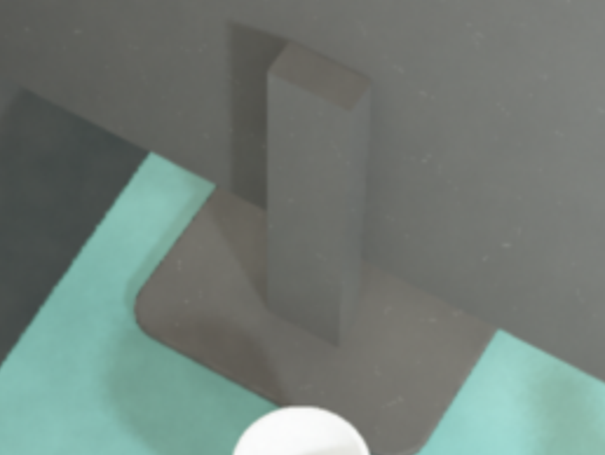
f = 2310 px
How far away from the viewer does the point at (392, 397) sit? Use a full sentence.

Relative to the camera, the point at (392, 397) sits at a depth of 151 cm.

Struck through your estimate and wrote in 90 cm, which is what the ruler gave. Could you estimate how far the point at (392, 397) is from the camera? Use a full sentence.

The distance between the lens and the point at (392, 397) is 90 cm.

